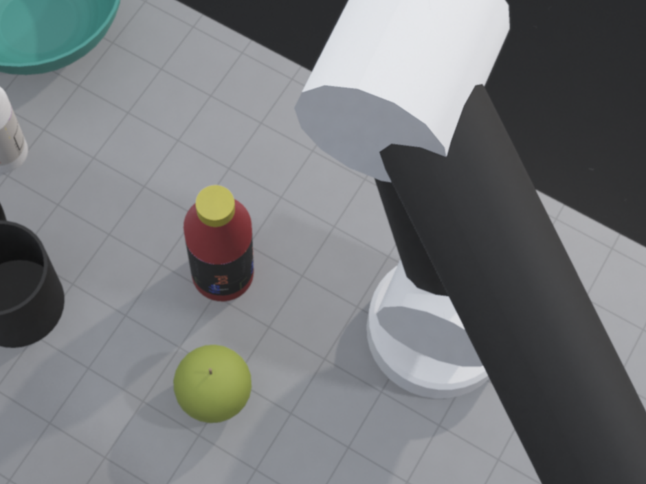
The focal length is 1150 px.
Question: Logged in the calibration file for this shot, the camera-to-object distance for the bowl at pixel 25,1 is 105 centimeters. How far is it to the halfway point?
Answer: 52.5 centimeters

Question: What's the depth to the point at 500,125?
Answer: 61.1 centimeters

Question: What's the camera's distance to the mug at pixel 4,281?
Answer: 94.2 centimeters

